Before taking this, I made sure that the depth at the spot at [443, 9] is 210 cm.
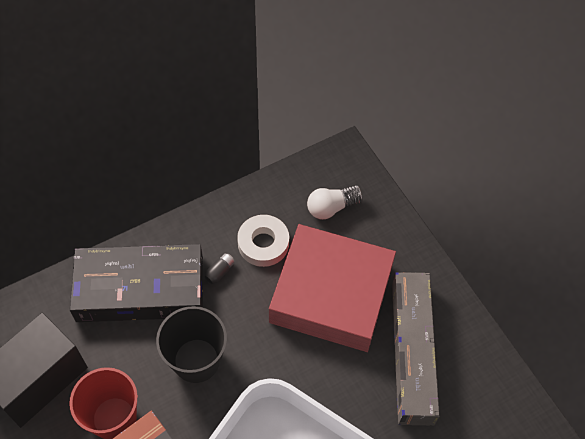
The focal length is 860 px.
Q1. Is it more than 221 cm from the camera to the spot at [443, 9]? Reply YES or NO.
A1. NO.

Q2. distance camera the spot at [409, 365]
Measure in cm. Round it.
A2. ~92 cm.

